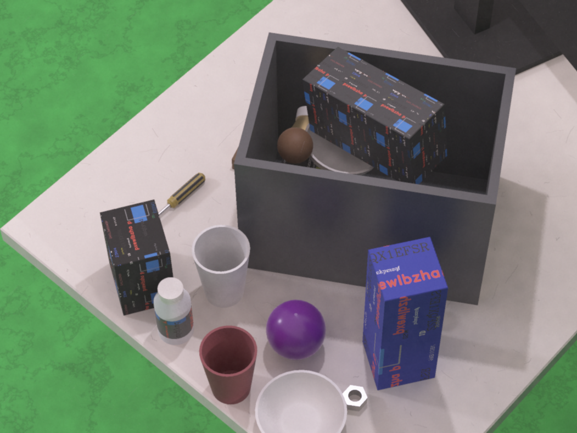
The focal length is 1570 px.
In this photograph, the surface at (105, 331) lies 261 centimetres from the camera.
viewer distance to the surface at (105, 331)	261 centimetres
